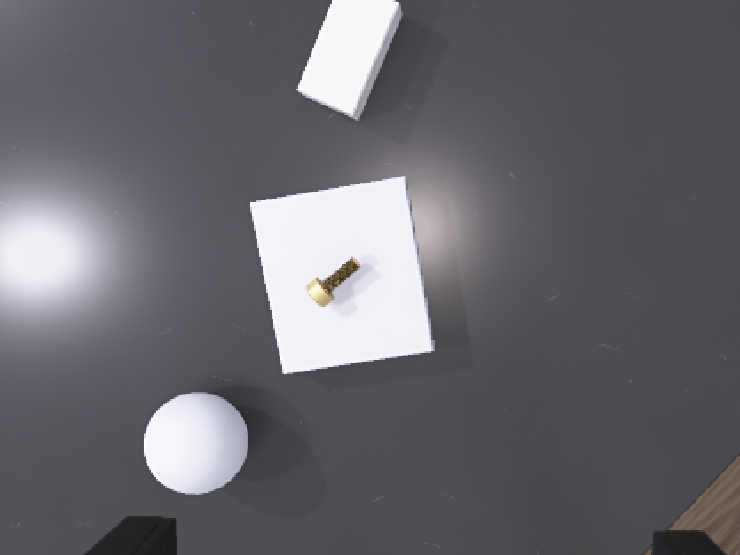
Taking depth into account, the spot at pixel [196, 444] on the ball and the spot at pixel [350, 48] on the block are 22.2 centimetres apart.
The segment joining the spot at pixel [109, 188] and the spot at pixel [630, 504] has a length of 35.8 centimetres.
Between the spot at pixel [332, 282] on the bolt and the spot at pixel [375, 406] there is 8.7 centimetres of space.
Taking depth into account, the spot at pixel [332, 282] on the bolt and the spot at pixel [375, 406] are 8.7 centimetres apart.
